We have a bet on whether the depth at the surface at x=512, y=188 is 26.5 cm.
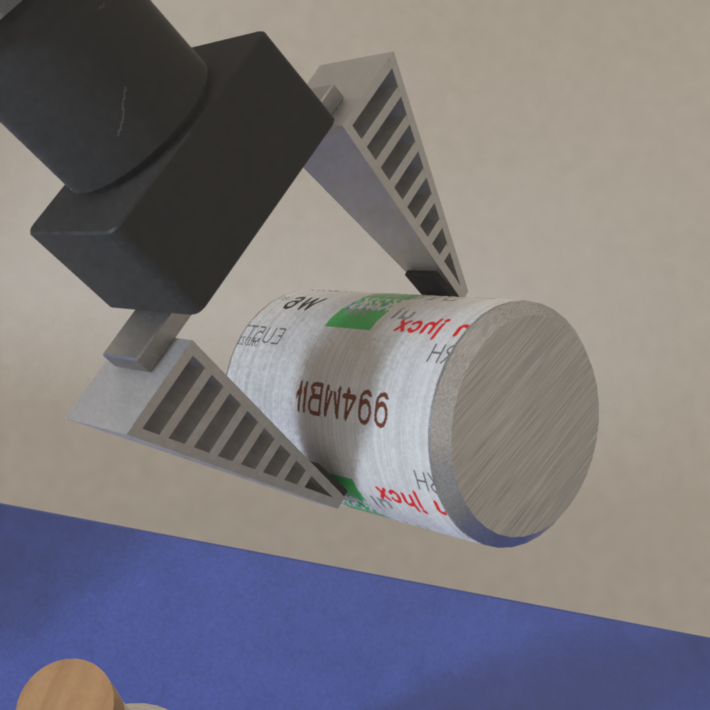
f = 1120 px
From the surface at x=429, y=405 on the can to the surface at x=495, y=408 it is 2.2 cm.
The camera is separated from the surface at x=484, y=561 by 157.3 cm.
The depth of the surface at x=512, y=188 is 196.7 cm.
